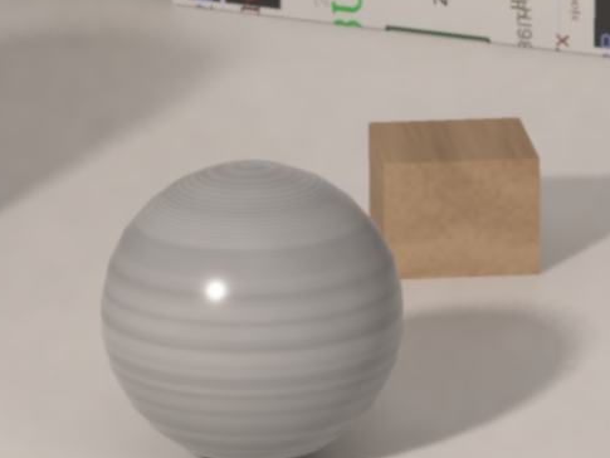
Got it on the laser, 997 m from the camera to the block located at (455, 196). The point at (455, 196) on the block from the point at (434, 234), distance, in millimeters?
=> 10 mm.
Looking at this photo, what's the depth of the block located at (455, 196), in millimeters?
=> About 997 mm, going by the photo. Is 997 m a typo?
